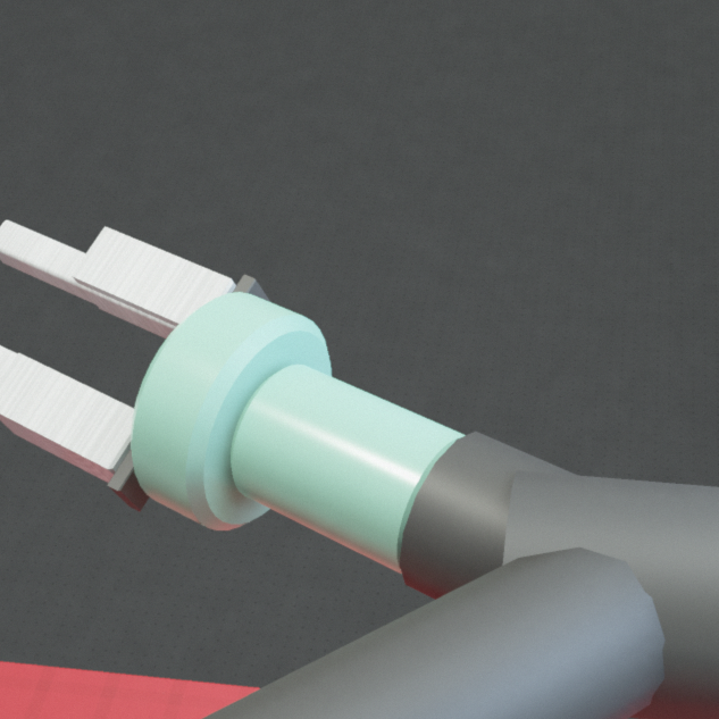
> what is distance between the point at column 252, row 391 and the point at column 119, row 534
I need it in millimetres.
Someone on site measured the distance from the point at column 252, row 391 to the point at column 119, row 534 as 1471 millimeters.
The answer is 1471 millimeters.
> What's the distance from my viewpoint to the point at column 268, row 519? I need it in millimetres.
1936 millimeters from the camera.
